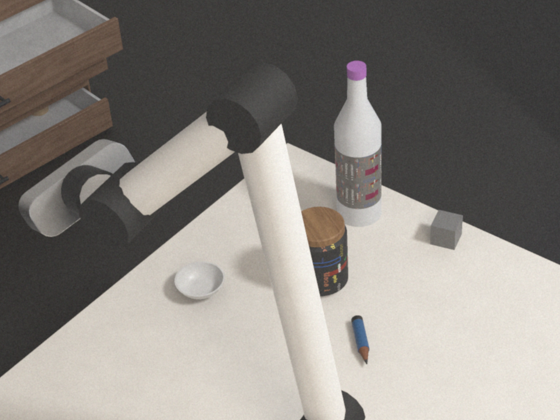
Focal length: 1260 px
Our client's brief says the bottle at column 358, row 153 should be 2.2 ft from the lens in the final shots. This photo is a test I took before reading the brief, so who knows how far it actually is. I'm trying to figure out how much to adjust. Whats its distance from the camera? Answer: about 6.6 ft
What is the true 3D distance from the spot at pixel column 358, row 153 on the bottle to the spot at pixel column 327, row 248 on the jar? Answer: about 0.6 ft
